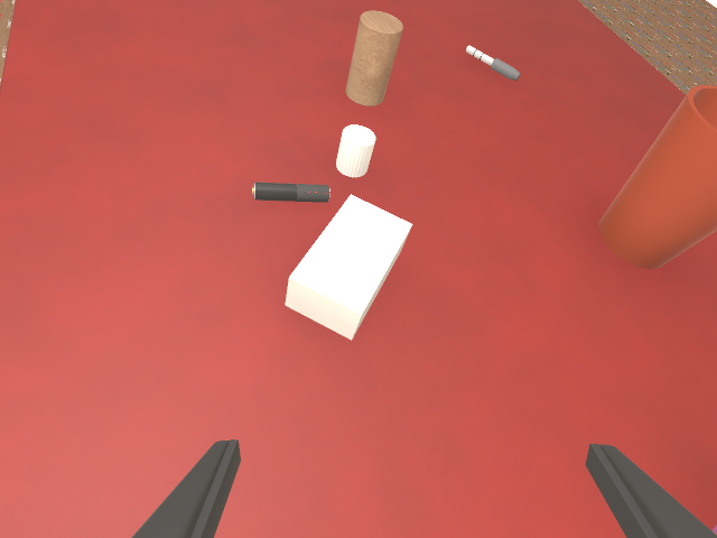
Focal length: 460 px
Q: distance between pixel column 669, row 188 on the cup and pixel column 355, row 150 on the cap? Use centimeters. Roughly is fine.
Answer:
The vector from pixel column 669, row 188 on the cup to pixel column 355, row 150 on the cap has a length of 18 cm.
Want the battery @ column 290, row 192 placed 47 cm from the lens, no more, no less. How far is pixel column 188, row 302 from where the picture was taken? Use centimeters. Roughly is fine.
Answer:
Relative to the camera, pixel column 188, row 302 sits at a depth of 22 cm.
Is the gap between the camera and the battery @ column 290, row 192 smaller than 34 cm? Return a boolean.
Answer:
True
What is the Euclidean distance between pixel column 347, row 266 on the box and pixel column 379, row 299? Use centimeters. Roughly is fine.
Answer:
In the real scene, pixel column 347, row 266 on the box and pixel column 379, row 299 are separated by 3 cm, point to point.
